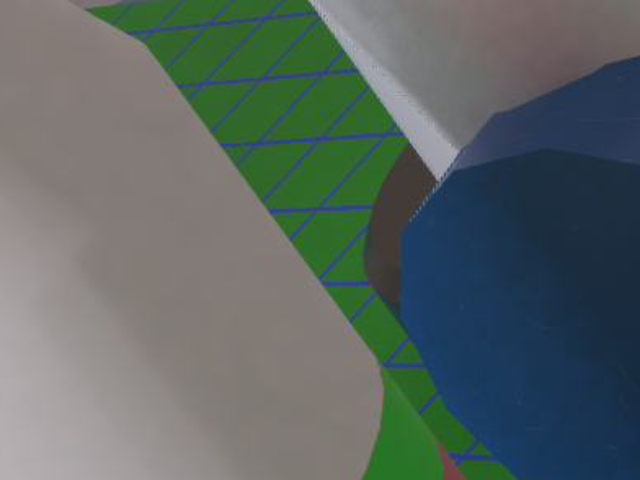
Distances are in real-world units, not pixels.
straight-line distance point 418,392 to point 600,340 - 10 in
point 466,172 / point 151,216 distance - 5 in
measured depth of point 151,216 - 14 in
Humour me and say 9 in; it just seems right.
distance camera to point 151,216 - 14 in
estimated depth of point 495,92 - 19 in
